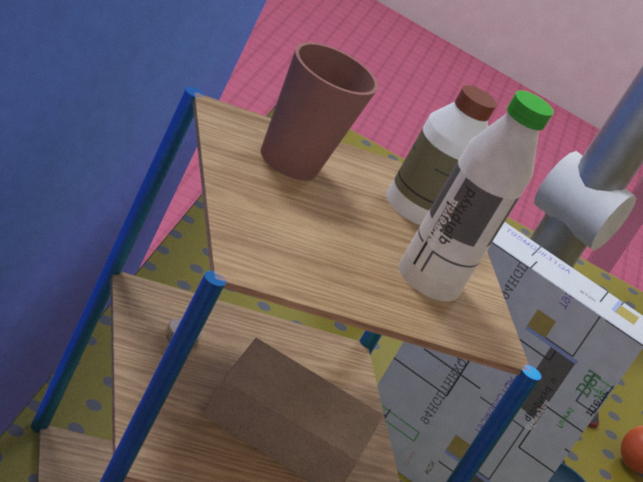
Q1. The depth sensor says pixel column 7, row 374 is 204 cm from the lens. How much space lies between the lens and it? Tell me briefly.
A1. The depth is 204 cm.

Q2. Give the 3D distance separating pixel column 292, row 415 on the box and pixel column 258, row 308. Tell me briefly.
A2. 63.2 cm

